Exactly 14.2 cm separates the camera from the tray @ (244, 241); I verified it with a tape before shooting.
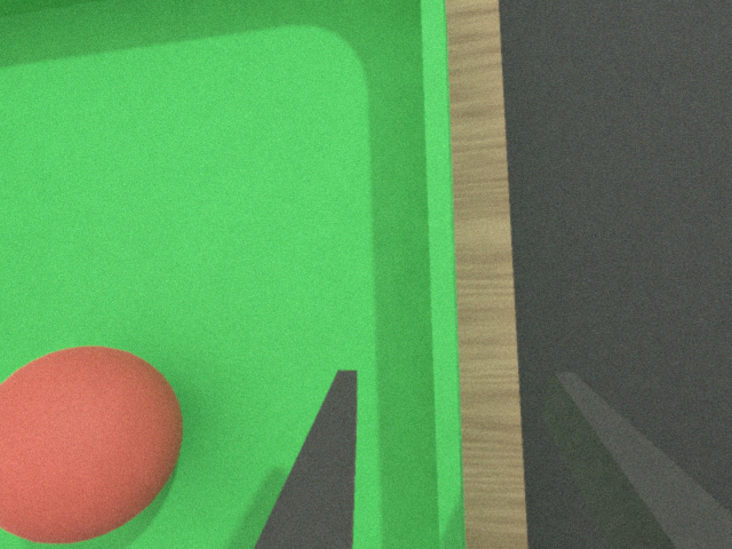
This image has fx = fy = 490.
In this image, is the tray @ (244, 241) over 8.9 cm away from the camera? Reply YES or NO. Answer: YES.
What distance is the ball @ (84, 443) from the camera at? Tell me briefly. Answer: The ball @ (84, 443) is at a depth of 10.5 cm.
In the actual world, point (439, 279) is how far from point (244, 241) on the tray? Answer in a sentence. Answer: In the real scene, point (244, 241) on the tray and point (439, 279) are separated by 6.4 cm, point to point.
